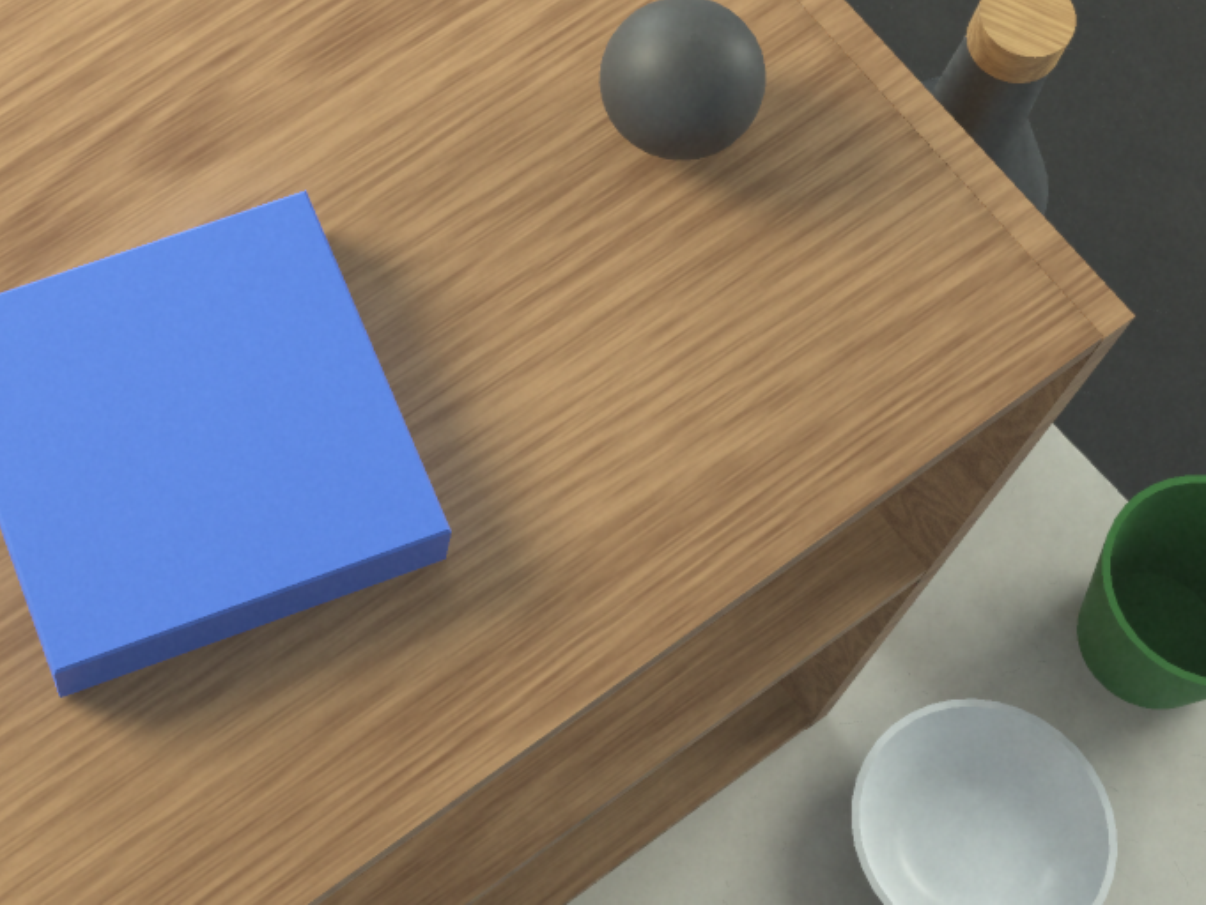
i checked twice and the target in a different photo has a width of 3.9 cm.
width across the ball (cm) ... 4.2
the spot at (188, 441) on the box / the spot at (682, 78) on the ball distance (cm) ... 15.5
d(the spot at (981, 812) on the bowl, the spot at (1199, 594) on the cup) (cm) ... 13.1
